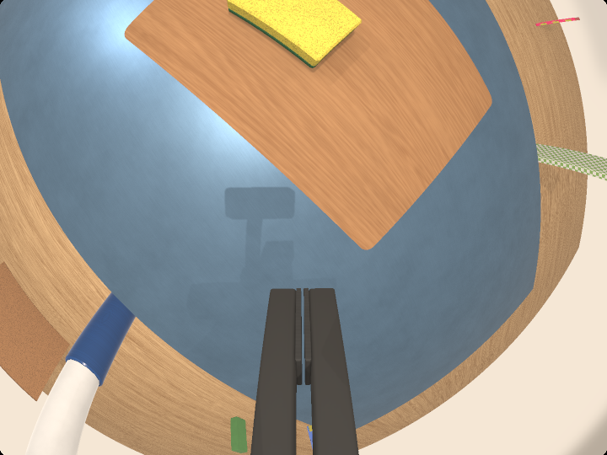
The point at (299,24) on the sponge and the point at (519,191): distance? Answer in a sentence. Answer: As the crow flies, the point at (299,24) on the sponge to the point at (519,191) is 45.6 cm.
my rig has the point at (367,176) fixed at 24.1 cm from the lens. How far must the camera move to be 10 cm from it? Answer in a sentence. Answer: It works out to 14.1 cm.
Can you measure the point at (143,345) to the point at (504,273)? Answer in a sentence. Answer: The Euclidean distance from the point at (143,345) to the point at (504,273) measures 180.6 cm.
